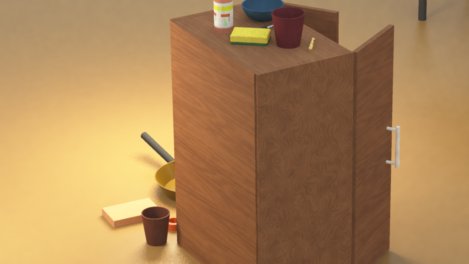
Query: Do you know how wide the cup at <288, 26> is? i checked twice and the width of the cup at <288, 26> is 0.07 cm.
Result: It looks closer to 0.07 m, so I'd double-check that 0.07 cm.
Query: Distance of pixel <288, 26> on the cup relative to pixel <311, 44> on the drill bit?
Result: My estimate is 0.08 m.
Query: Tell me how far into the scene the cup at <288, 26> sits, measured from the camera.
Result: I'd estimate 4.46 m.
